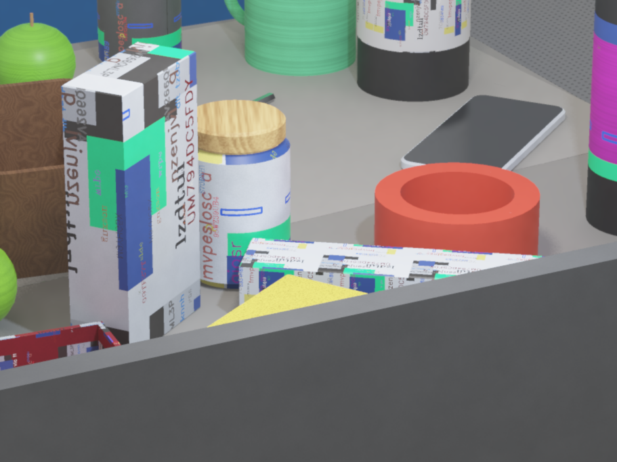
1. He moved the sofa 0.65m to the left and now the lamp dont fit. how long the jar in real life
0.1m
